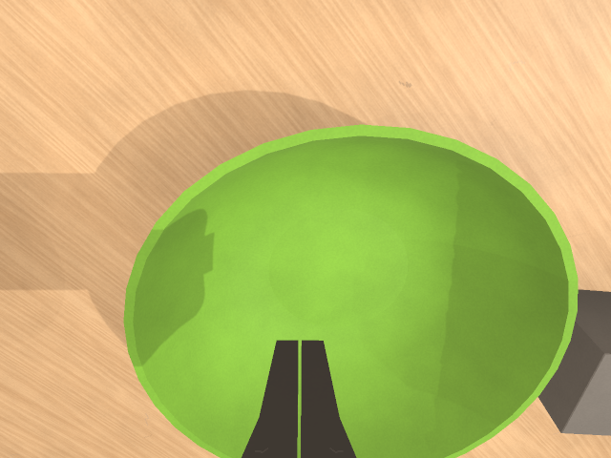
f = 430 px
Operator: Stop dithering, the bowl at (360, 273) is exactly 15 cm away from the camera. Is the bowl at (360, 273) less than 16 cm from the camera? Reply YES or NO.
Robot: YES
